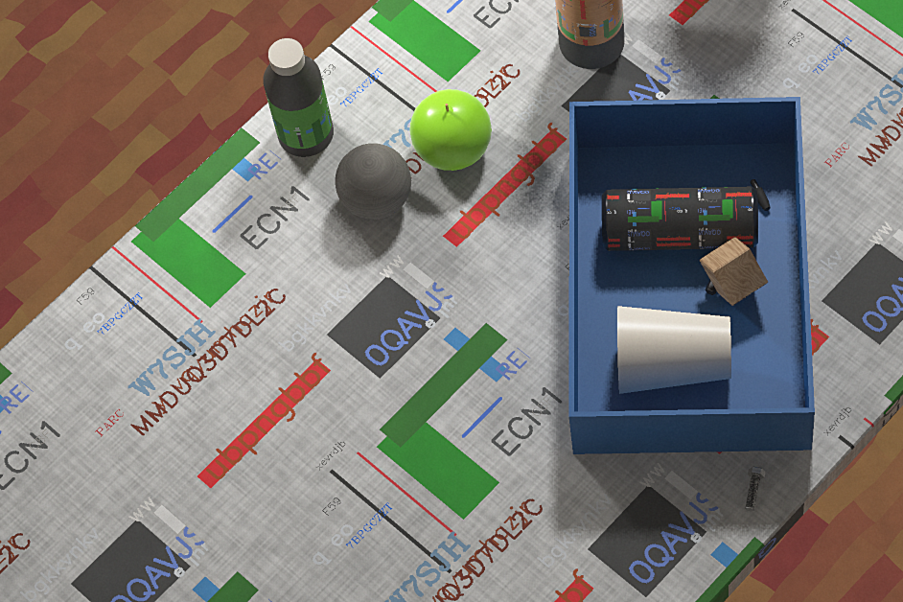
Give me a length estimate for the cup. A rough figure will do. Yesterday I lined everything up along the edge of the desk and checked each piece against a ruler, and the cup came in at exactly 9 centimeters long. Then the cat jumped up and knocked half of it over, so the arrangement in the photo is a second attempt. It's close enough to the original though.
9 centimeters

